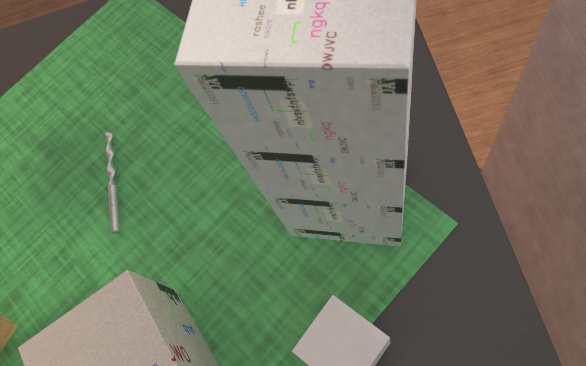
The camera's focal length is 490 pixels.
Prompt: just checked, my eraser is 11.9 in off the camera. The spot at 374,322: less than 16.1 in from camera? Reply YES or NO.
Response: YES

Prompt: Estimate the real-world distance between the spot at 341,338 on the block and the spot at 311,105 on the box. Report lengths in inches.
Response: 5.8

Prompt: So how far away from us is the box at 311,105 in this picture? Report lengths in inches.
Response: 6.5

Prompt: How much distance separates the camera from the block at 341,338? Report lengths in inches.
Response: 10.3

